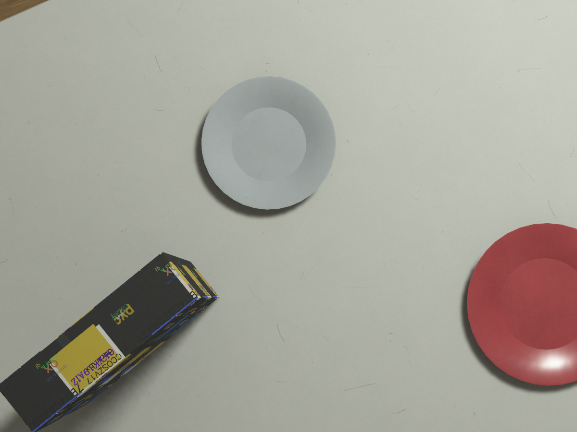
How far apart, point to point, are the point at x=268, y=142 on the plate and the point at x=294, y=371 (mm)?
277 mm
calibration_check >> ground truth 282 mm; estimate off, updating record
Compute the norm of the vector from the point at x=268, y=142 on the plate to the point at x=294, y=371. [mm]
282 mm
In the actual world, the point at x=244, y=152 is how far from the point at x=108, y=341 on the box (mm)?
382 mm
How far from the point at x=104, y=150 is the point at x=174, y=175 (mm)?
93 mm
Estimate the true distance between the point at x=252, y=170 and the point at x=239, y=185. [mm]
27 mm
